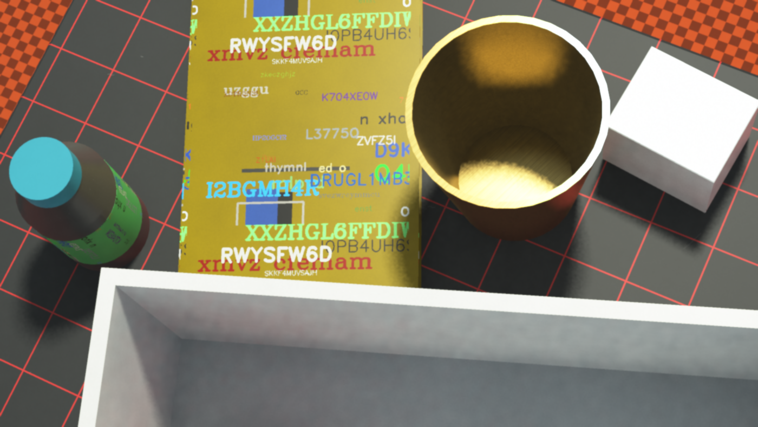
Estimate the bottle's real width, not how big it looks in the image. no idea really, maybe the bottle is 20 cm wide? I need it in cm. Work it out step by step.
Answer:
Depth: about 72.7 cm
Endpoints: (47, 238), (108, 164)
Apparent size = sqrt((108 - 47)^2 + (238 - 164)^2) = 96 px
Focal length: about 1540 px
Actual size = depth * apparent size / focal length = 72.7 * 96 / 1540 = 4.5 cm
